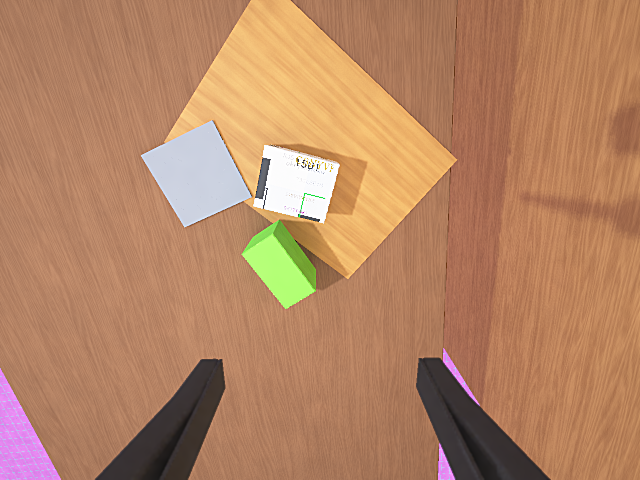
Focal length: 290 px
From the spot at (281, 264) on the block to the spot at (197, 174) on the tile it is 15.9 cm.
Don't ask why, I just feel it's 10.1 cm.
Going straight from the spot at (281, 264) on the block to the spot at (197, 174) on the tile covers 15.9 cm.
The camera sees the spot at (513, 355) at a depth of 80.1 cm.
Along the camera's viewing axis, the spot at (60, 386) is 47.9 cm out.
